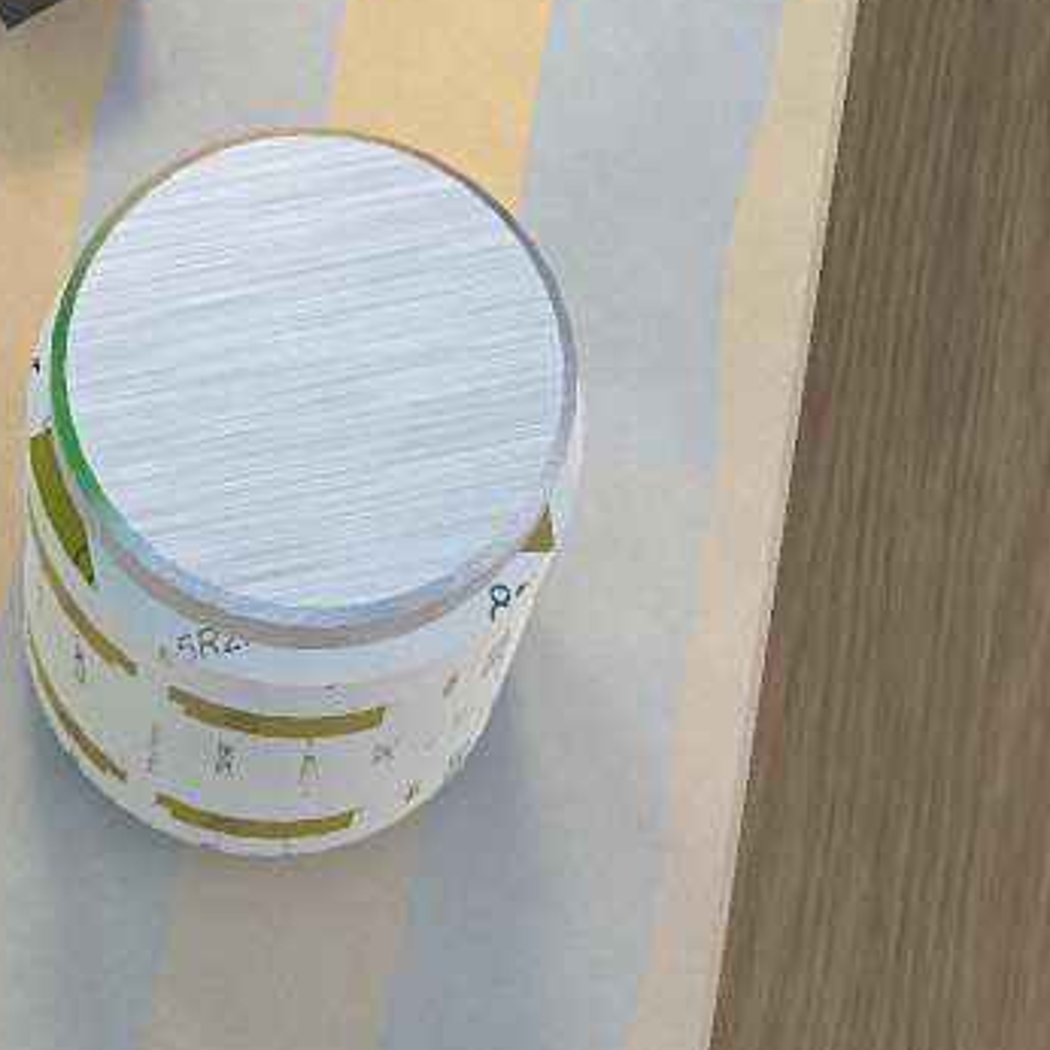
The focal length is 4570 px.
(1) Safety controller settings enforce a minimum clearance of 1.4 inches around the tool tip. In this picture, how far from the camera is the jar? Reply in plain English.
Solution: Relative to the camera, the jar sits at a depth of 22.8 inches.
